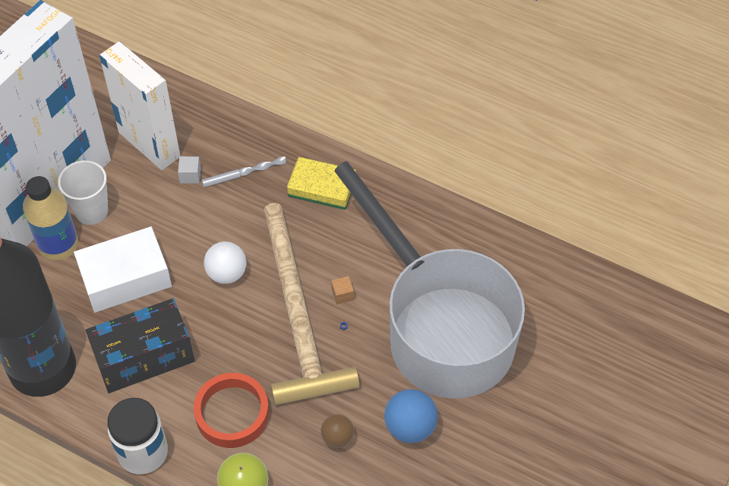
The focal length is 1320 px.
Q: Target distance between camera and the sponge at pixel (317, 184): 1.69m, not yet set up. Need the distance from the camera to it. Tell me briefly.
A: About 1.85m.
